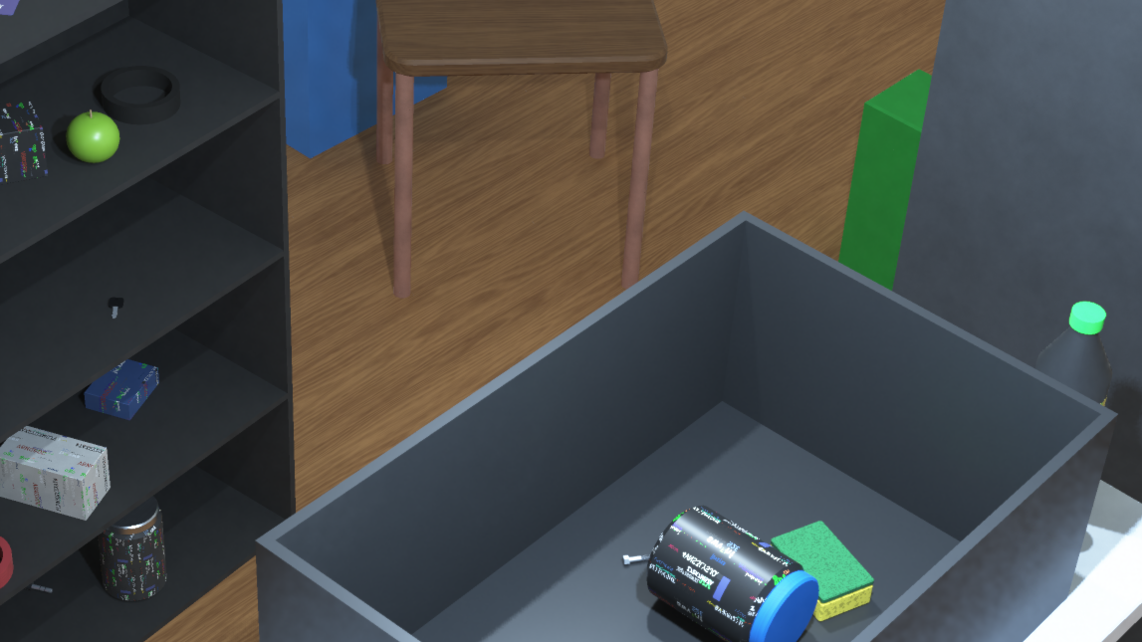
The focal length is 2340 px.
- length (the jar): 0.5 ft.
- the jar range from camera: 6.4 ft.
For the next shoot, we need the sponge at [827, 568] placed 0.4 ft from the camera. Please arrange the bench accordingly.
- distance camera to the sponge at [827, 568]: 6.7 ft.
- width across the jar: 0.3 ft.
